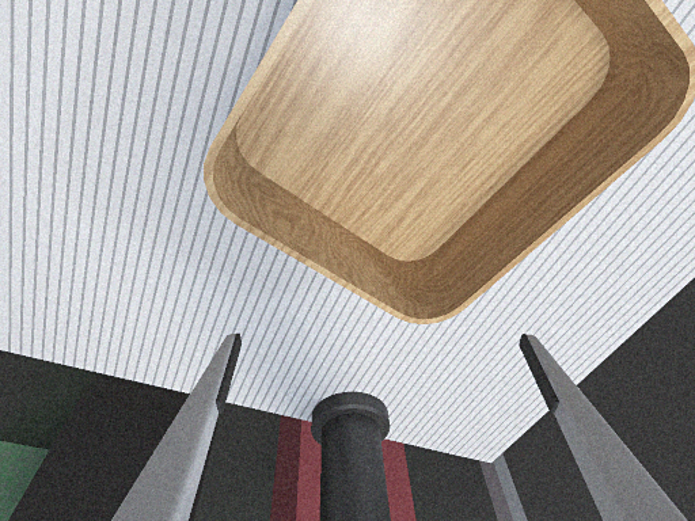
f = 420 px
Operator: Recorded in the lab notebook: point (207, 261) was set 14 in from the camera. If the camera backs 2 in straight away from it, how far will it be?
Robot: 16 in
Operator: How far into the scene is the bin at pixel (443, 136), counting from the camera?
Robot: 12 in
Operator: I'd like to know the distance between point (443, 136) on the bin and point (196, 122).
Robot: 7 in
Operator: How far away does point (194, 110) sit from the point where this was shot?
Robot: 11 in
